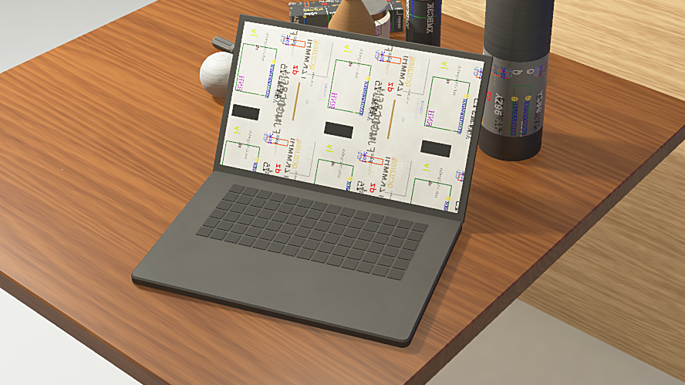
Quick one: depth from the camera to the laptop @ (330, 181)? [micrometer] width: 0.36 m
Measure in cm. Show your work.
Real span: about 36.0 cm (from the question)
Opposite edges: (217, 146), (466, 206)
Apparent span = sqrt((466 - 217)^2 + (206 - 146)^2) = 256 px
Focal length: about 1190 px
Depth = focal length * real span / apparent span = 1190 * 36.0 / 256 = 167.3 cm
